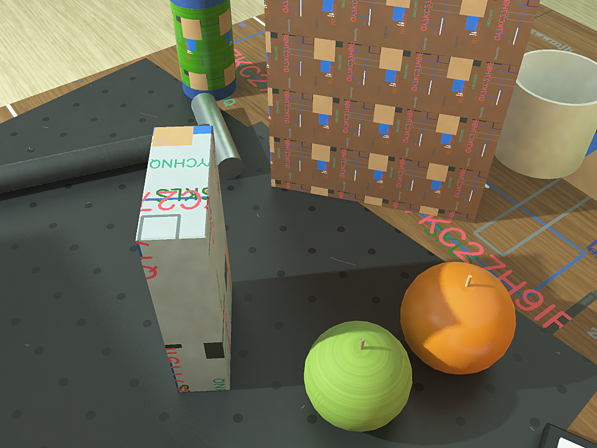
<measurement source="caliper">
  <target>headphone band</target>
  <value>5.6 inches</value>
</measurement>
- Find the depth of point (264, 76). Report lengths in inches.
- approximately 28.8 inches
